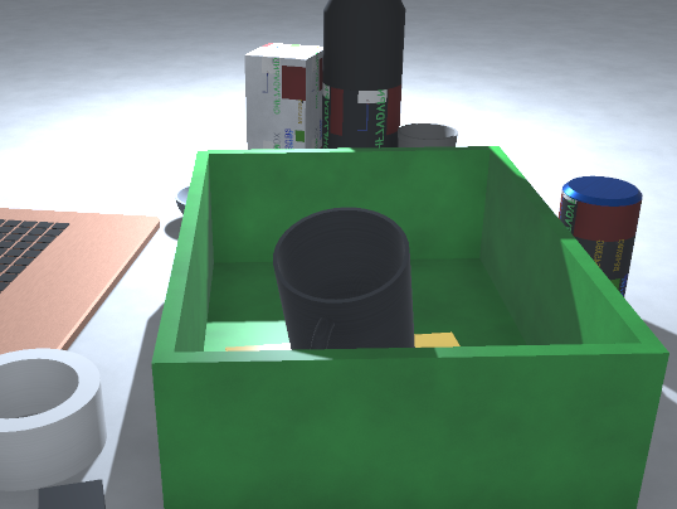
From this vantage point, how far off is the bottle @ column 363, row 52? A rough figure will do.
92 centimetres

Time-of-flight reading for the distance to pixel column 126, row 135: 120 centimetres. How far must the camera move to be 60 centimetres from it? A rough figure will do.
60 centimetres

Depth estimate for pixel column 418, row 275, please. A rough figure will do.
80 centimetres

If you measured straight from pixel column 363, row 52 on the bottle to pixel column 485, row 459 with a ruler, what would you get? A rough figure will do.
47 centimetres

